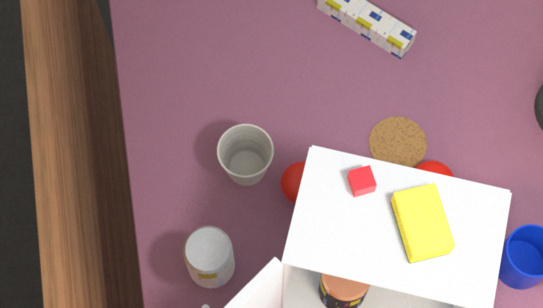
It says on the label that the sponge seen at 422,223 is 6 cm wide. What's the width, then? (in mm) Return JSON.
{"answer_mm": 60}

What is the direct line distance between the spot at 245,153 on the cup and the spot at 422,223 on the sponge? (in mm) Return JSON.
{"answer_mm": 462}

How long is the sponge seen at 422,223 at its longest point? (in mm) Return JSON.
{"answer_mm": 90}

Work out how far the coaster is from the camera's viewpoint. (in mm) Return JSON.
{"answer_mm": 1572}

